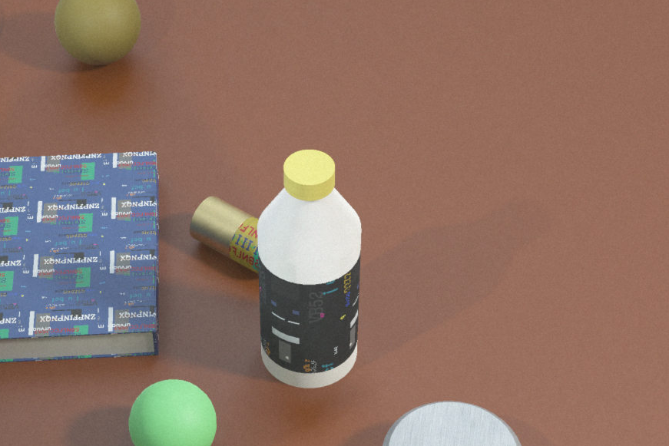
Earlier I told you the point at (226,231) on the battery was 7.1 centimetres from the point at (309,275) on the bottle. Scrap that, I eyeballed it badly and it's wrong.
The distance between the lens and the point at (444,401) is 102.7 centimetres.
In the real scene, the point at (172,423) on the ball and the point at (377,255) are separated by 22.9 centimetres, point to point.
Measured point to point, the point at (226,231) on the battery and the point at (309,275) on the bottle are 14.8 centimetres apart.
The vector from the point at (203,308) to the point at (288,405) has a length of 10 centimetres.
